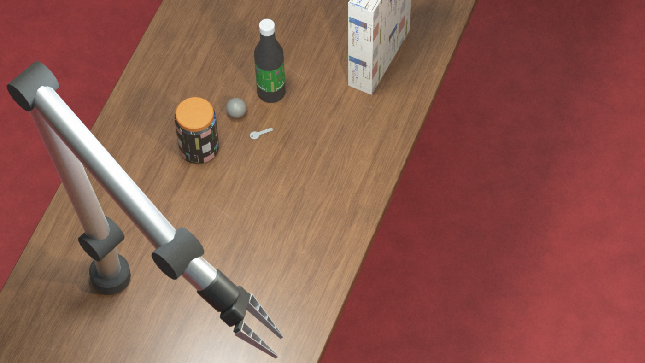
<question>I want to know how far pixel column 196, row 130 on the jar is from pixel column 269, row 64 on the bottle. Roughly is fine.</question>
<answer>Estimated: 0.2 meters.</answer>
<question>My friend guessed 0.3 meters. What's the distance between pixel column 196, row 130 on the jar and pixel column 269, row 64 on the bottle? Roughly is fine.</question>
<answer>About 0.2 meters, straight-line.</answer>
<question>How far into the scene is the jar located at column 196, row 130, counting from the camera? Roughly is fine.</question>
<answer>3.4 meters.</answer>
